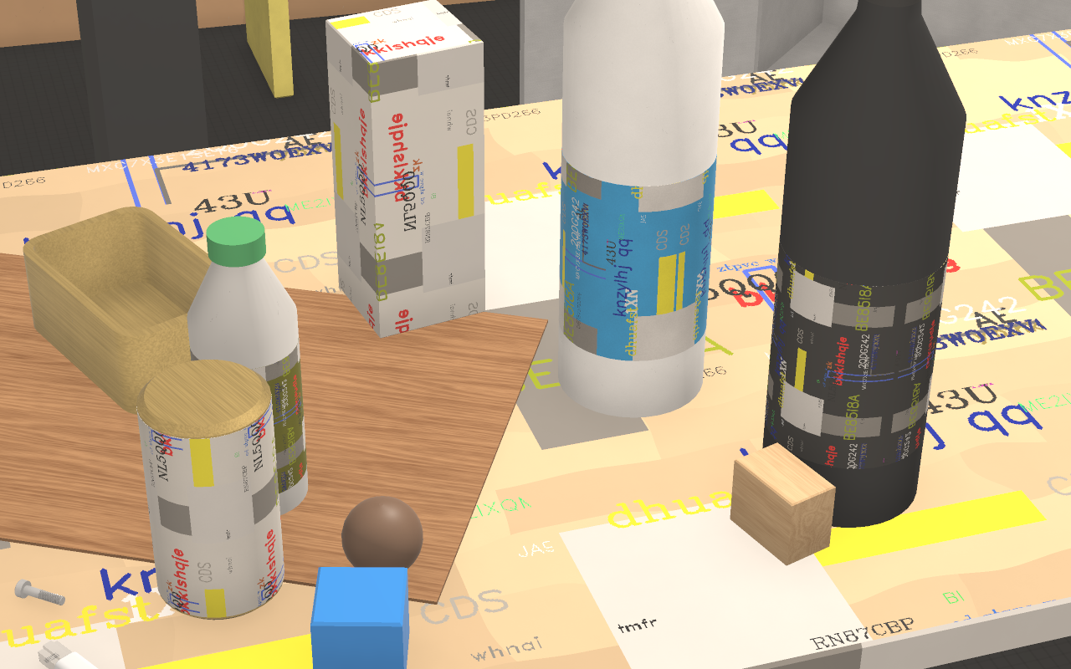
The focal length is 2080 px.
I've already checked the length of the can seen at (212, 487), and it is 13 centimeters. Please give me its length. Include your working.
Real span: about 13.0 cm (your figure)
No estimate is needed, so the answer is 13.0 cm.
